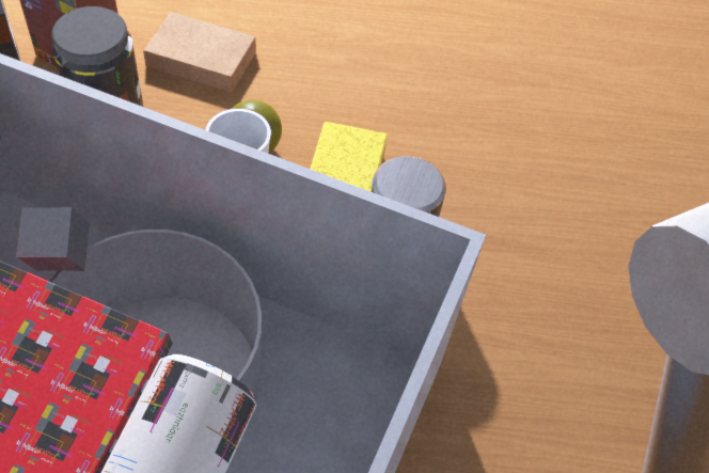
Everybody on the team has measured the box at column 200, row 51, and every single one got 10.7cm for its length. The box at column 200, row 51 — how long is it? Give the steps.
Real span = 10.7 cm (from the question)
There's nothing to calculate: the length is 10.7 cm.
